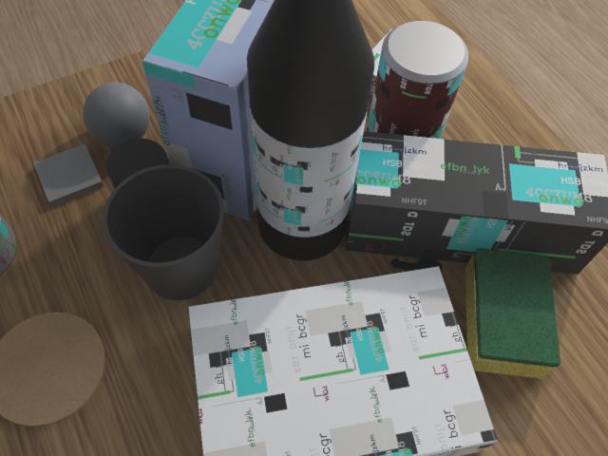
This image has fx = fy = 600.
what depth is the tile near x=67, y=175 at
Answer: About 52.4 centimeters
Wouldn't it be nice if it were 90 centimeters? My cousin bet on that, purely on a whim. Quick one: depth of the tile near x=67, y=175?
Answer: About 52.4 centimeters
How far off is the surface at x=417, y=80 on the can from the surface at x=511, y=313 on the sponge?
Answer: About 18.5 centimeters
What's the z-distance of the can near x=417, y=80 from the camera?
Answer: About 44.2 centimeters
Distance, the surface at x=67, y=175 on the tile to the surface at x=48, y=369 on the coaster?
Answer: About 17.2 centimeters
